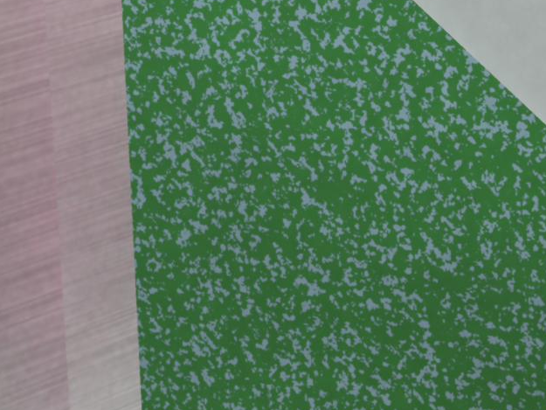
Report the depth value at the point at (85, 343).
It's 26.2 centimeters away.
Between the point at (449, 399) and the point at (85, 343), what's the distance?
Somewhere around 48.1 centimeters.
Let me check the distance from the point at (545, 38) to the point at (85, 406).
Somewhere around 9.8 centimeters.
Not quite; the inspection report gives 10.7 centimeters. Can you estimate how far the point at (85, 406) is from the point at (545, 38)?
It comes to 10.7 centimeters.
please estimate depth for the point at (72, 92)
The camera is 27.4 centimeters from the point at (72, 92).
